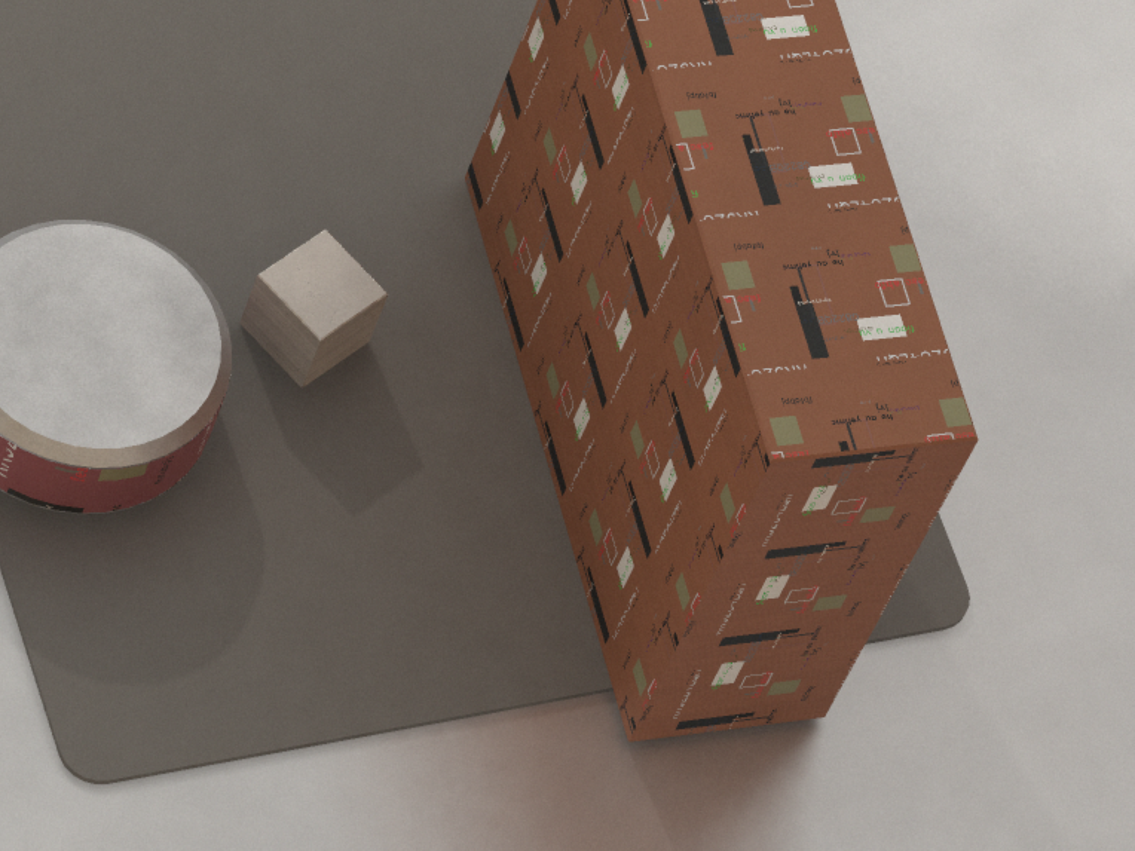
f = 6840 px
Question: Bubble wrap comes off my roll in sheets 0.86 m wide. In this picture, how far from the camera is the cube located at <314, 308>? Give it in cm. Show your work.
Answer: Actual size ≈ 3.8 cm
Edge pixels: (268, 351), (358, 265)
Size in the image = √((358 − 268)² + (351 − 265)²) = 124 px
Depth = focal length × actual size / size in the image = 6840 × 3.8 / 124 = 209.6 cm
